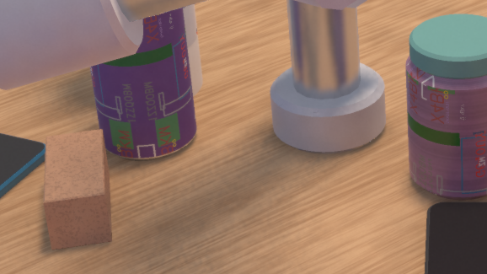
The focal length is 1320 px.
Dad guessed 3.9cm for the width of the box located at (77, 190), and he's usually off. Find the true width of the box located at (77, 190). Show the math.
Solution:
Distance ≈ 79.8 cm
Edges: (44, 193), (108, 185)
Size in pixels = √((108 - 44)² + (193 - 185)²) = 64 px
Actual size = distance · size in pixels / focal length = 79.8 · 64 / 1320 = 3.9 cm
